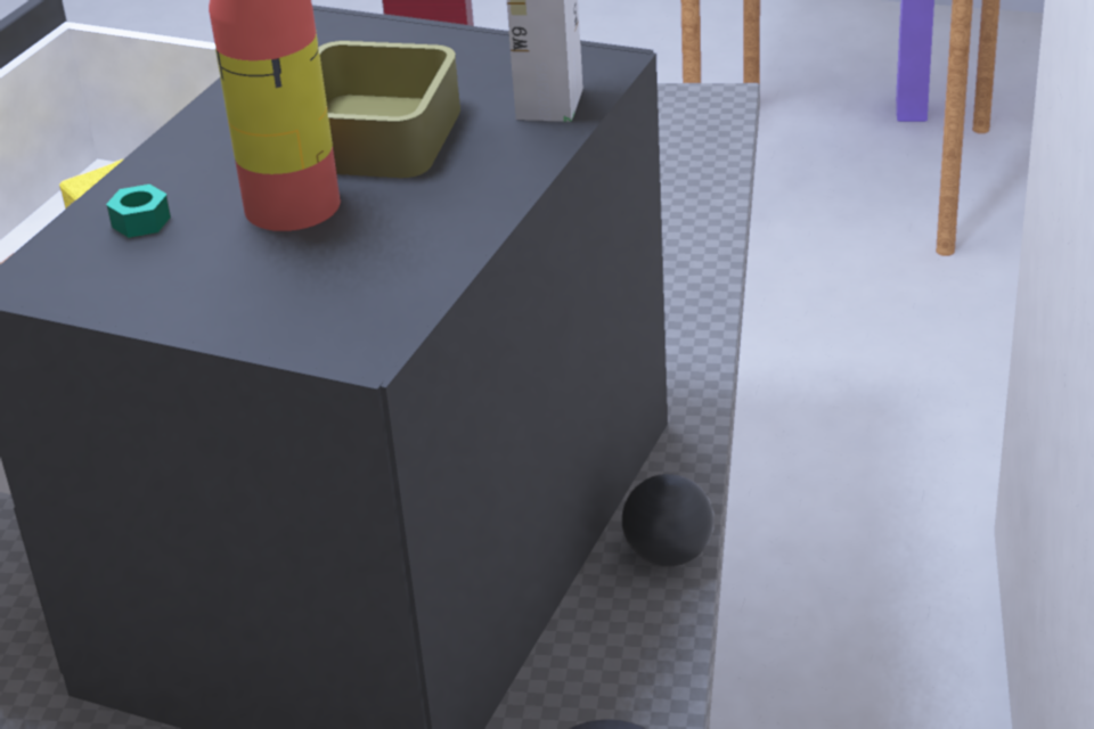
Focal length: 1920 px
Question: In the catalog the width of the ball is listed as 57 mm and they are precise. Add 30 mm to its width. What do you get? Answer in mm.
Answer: 87

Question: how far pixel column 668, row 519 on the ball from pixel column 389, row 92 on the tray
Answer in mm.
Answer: 308

